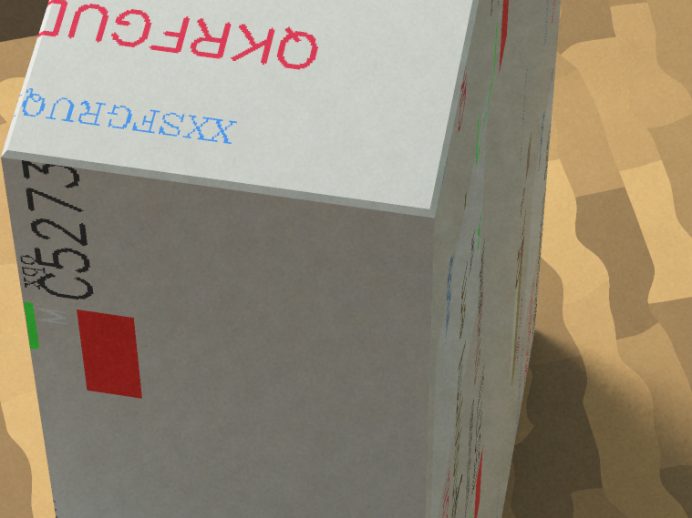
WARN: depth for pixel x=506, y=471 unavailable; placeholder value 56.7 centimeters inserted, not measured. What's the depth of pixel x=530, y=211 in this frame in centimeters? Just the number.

67.3

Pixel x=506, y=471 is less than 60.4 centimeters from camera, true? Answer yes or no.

no

